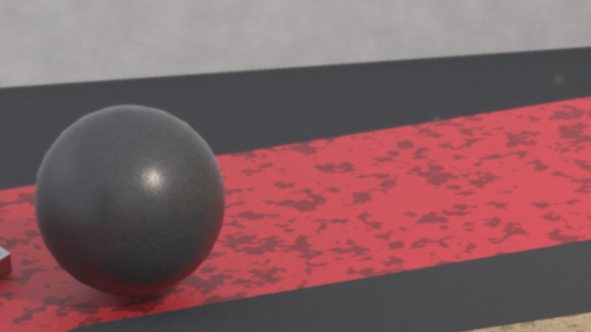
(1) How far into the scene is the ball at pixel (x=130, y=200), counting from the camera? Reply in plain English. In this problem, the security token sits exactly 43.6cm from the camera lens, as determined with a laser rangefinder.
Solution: The camera is separated from the ball at pixel (x=130, y=200) by 40.7cm.
